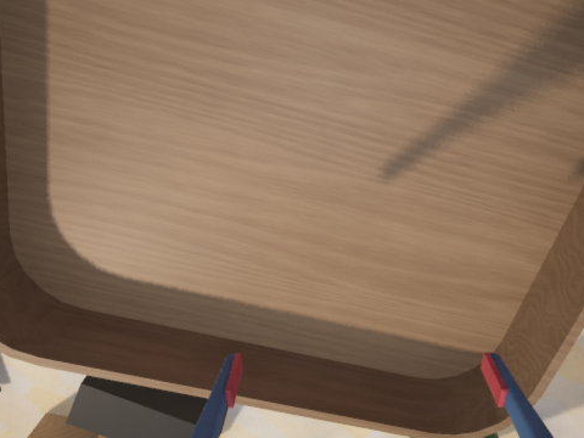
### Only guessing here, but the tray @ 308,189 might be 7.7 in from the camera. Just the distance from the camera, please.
I'd say 7.1 in.

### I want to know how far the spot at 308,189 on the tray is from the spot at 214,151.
About 1.7 in, straight-line.

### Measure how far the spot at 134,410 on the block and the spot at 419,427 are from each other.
Around 5.6 in.

